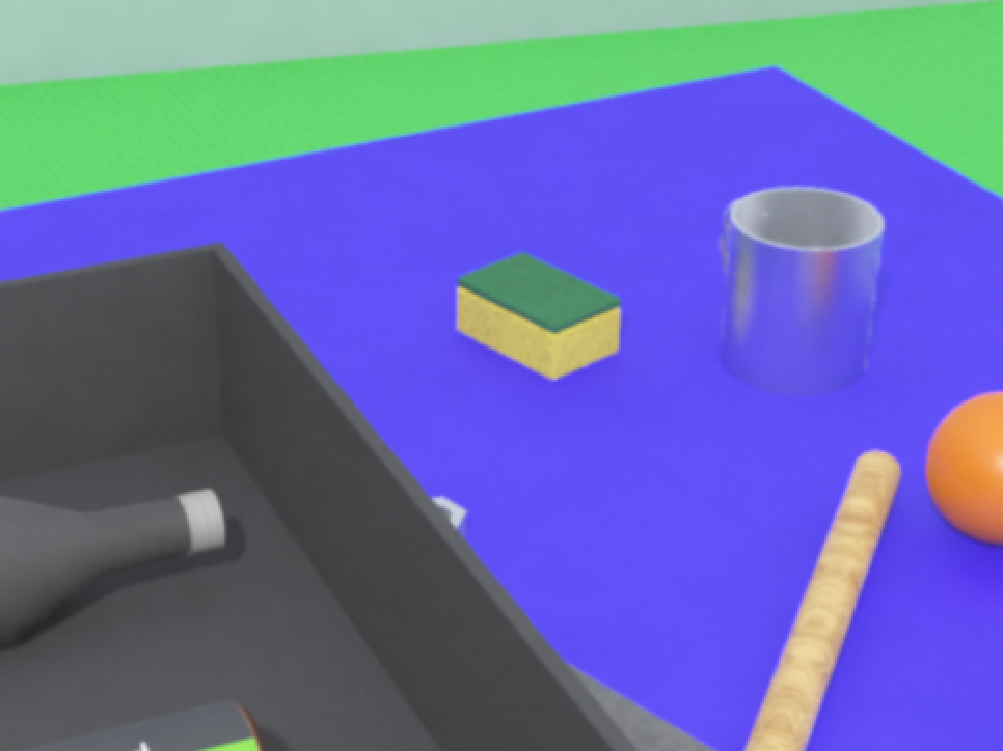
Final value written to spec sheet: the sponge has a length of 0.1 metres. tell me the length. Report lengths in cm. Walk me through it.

Physical size ≈ 10.0 cm (from the question)
There's nothing to calculate: the length is 10.0 cm.
